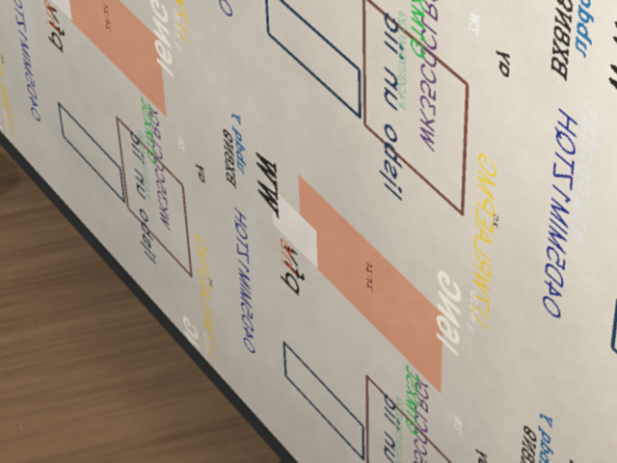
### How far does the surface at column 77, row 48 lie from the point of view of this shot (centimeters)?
71.8 cm

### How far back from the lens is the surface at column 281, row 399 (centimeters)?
69.8 cm

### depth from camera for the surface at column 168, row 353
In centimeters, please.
91.1 cm

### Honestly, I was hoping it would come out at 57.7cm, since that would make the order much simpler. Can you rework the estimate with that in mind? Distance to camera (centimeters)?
91.1 cm

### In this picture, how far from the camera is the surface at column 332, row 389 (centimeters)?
65.5 cm

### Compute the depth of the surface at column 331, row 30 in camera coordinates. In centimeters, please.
54.6 cm

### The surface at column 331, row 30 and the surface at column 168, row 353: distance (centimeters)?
38.7 cm

